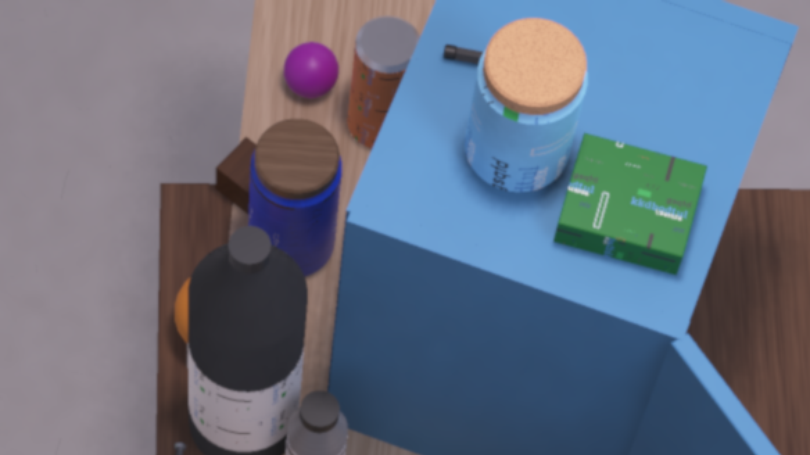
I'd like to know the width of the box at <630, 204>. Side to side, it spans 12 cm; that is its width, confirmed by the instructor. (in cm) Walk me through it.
Real span ≈ 12.0 cm (your figure)
There's nothing to calculate: the width is 12.0 cm.
